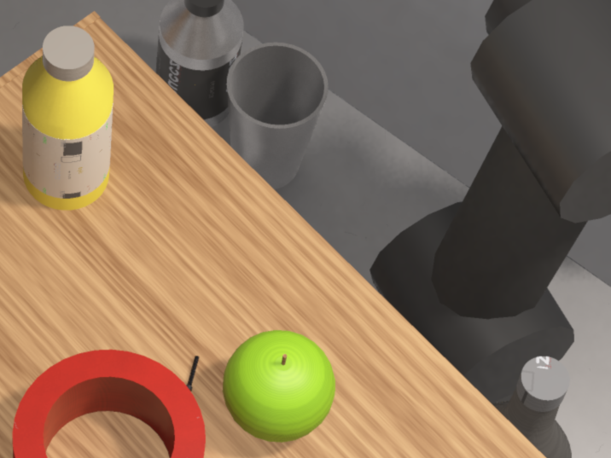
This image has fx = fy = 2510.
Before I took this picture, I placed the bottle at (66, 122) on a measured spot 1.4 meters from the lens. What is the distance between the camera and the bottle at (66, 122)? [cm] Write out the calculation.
Depth = 140.0 cm, as given
There's nothing to calculate: the depth is 140.0 cm.
